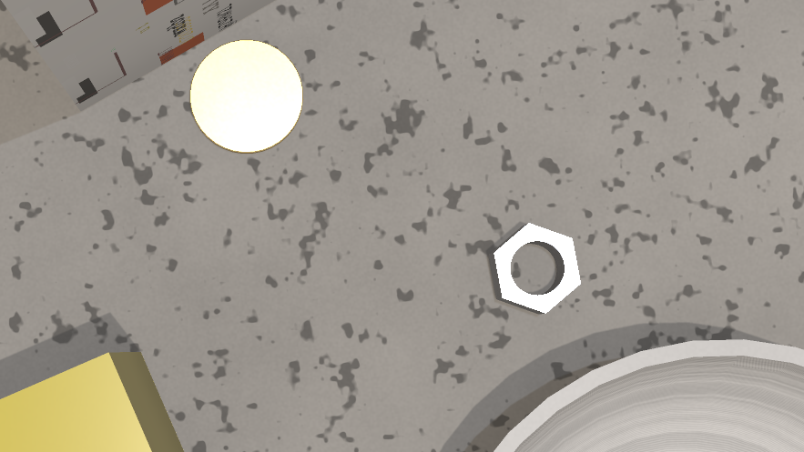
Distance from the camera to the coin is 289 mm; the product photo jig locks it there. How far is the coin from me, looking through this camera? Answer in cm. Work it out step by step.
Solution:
Depth ≈ 28.9 cm (from the question)
Answer: 28.9 cm
